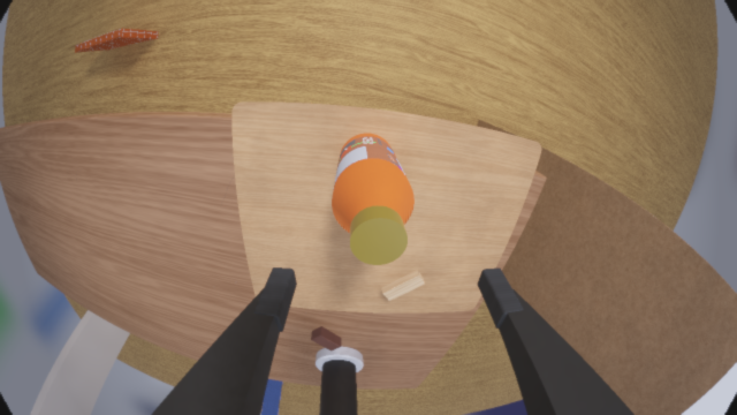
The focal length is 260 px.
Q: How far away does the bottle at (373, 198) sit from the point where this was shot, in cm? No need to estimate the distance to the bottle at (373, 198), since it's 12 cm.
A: 12 cm
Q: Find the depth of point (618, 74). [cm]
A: 80.3 cm
